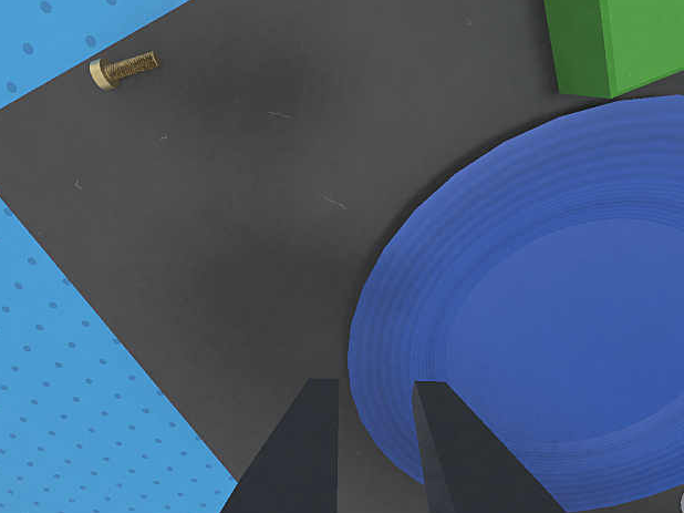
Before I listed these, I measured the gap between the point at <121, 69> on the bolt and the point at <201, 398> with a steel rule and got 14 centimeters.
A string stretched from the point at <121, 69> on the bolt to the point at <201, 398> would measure 14 centimeters.
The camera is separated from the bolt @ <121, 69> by 12 centimeters.
